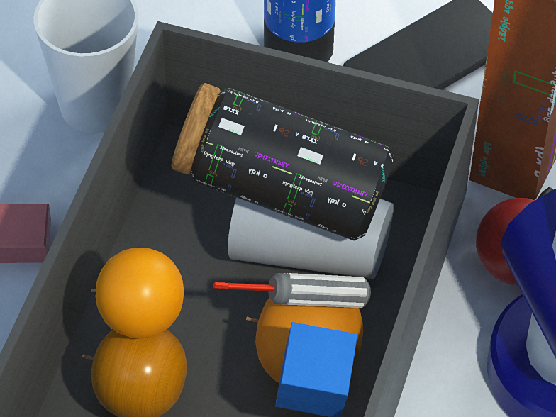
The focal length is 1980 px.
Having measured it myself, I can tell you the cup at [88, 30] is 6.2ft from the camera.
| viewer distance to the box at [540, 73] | 5.6ft |
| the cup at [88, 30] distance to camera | 6.2ft |
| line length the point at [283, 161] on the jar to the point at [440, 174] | 0.8ft |
